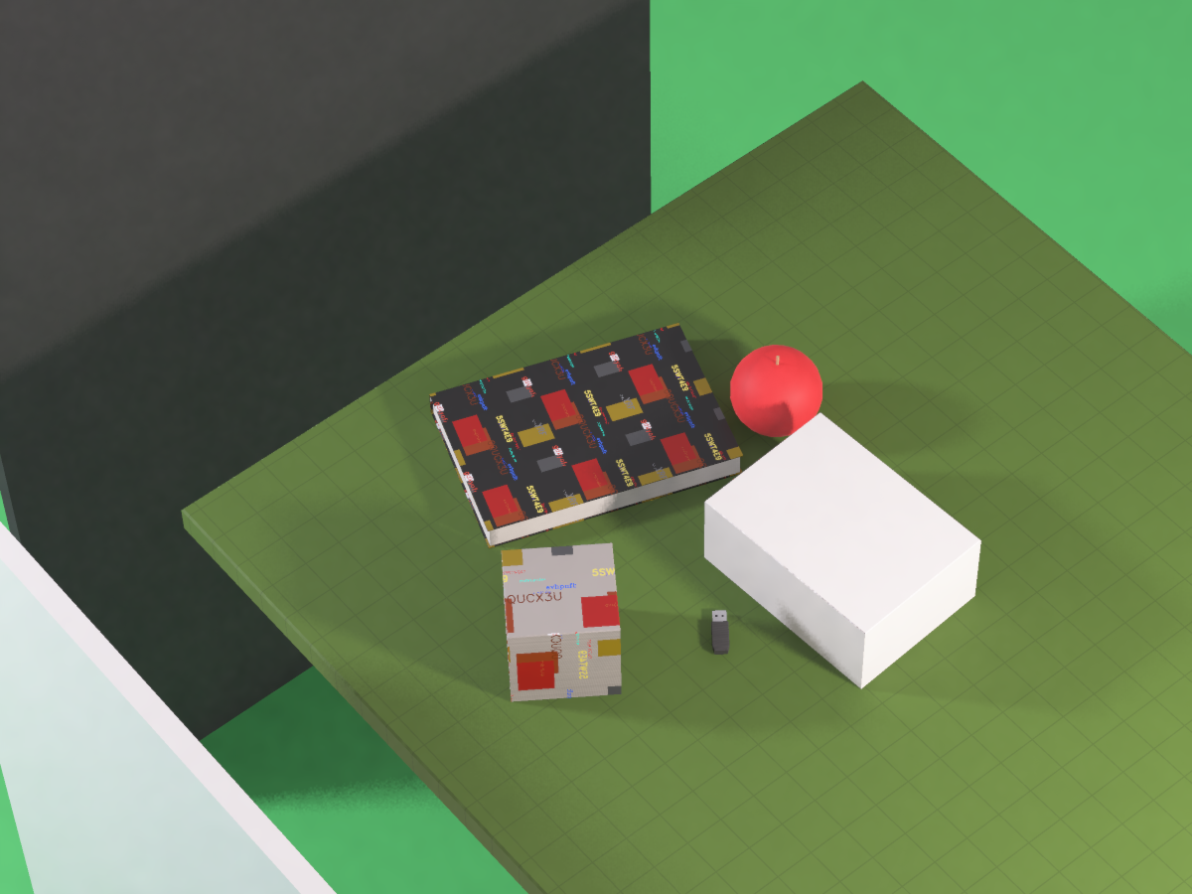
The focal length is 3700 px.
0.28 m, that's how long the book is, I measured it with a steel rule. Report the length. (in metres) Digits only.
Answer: 0.28
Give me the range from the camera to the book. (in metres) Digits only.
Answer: 3.79
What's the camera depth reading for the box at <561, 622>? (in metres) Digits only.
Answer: 3.55
